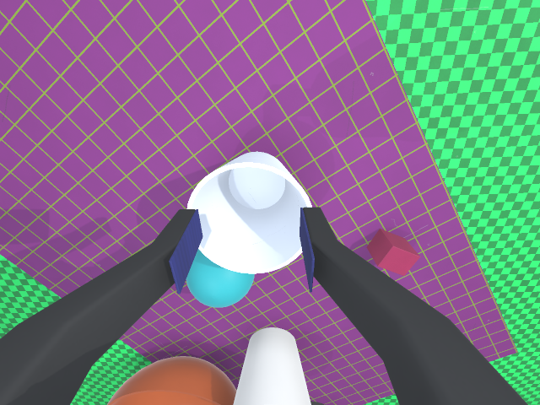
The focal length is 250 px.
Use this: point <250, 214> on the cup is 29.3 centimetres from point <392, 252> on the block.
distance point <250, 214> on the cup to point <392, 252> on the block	29.3 centimetres
